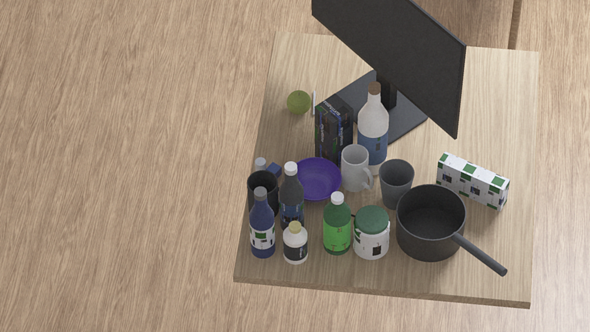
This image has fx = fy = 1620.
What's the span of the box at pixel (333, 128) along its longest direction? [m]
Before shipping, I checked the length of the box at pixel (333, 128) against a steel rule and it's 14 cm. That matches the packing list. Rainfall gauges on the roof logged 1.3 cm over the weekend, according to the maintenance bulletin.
0.14
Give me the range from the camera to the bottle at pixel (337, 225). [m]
2.94
